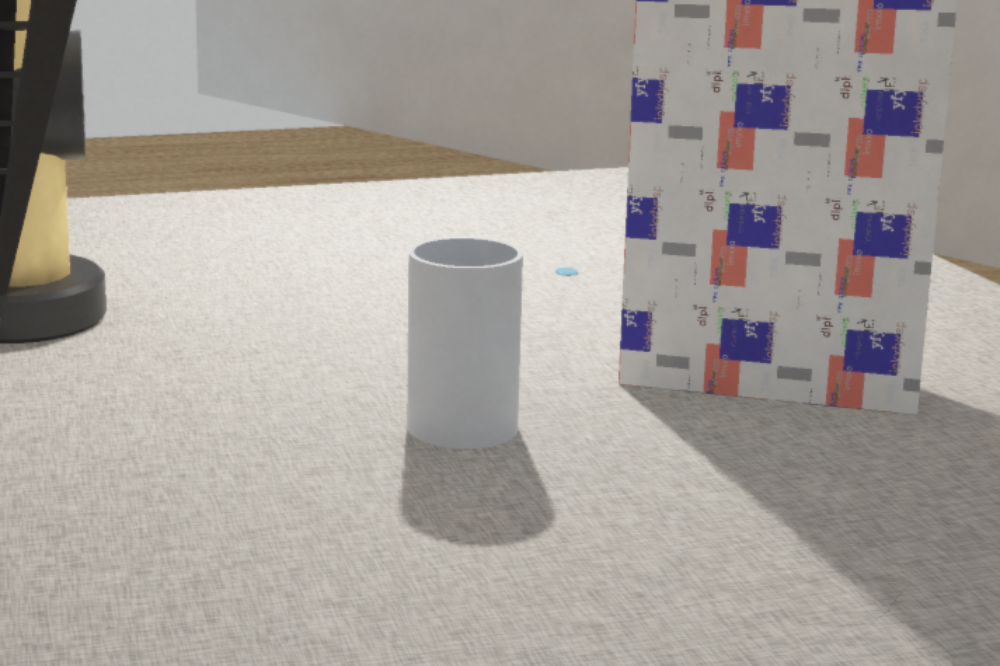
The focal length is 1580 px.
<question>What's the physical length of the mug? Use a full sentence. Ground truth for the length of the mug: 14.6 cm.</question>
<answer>Along its longest axis, the mug measures 14.6 cm.</answer>
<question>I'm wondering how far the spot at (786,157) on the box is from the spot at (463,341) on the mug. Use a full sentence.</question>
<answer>The vector from the spot at (463,341) on the mug to the spot at (786,157) on the box has a length of 26.6 cm.</answer>
